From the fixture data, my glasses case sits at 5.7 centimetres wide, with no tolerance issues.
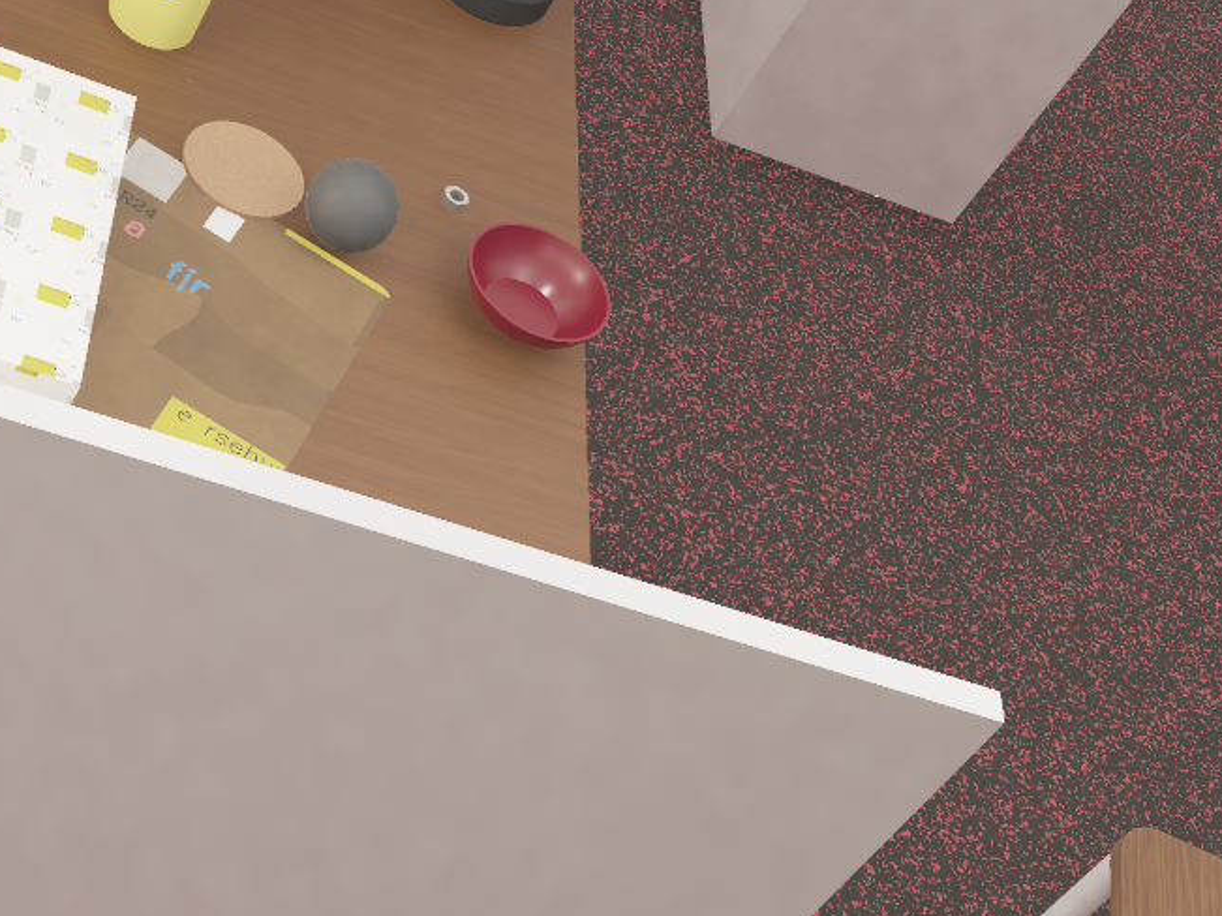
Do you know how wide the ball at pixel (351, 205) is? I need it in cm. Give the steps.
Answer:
Distance from the camera ≈ 208.0 cm
Edge pixels: (305, 206), (398, 206)
Apparent size = 398 - 305 = 93 px
Focal length ≈ 2770 px
Physical size = distance from the camera × apparent size / focal length = 208.0 × 93 / 2770 = 7.0 cm
